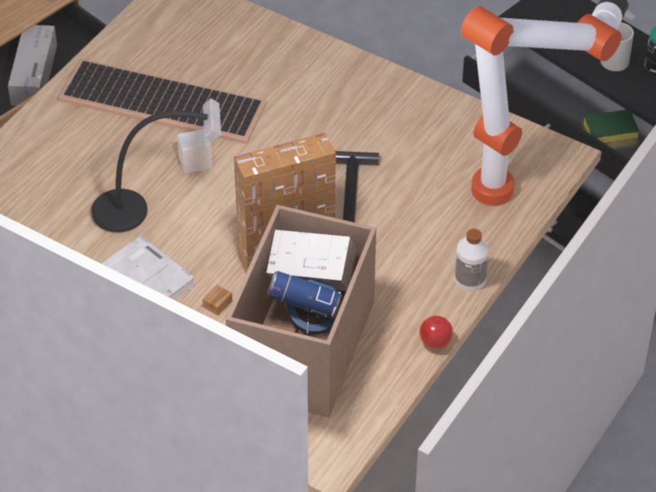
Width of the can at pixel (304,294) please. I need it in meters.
Approximately 0.05 m
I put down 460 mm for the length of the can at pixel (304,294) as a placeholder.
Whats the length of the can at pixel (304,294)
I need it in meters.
Approximately 0.13 m
